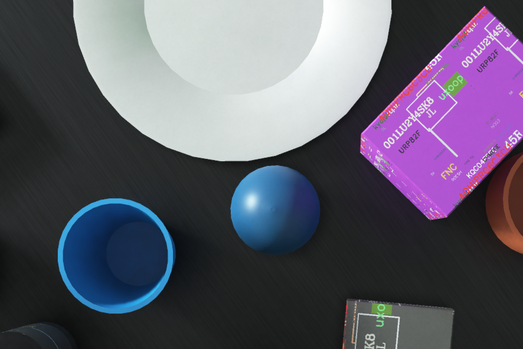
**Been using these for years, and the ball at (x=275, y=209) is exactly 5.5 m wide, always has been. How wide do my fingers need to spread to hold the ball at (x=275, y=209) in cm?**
I think there's been a mix-up: it looks like 5.5 centimeters, not 5.5 m.

